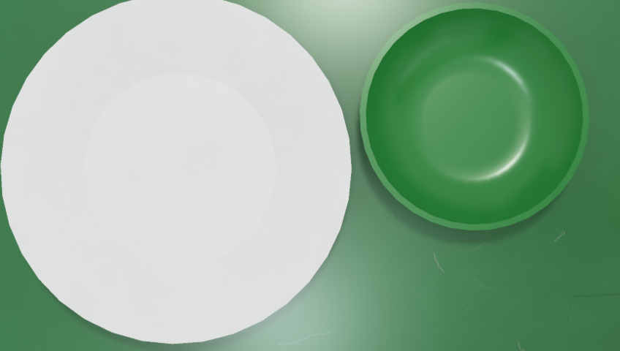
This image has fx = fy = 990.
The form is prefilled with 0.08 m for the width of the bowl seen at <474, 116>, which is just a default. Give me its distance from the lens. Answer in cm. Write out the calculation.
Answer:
Real size ≈ 11.2 cm
Opposite edges: (371, 65), (576, 167)
Apparent size = √((576 - 371)² + (167 - 65)²) = 229 px
Depth = focal length · real size / apparent size = 990 · 11.2 / 229 = 48.4 cm
